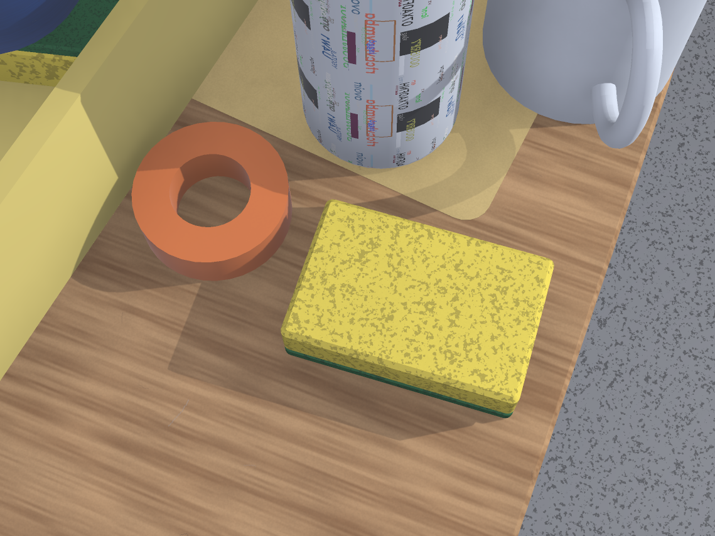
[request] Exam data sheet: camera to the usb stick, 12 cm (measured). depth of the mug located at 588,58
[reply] Approx. 39.1 cm
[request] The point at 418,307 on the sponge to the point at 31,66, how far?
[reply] Approx. 19.1 cm
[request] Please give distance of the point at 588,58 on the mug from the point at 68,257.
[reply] Approx. 21.4 cm
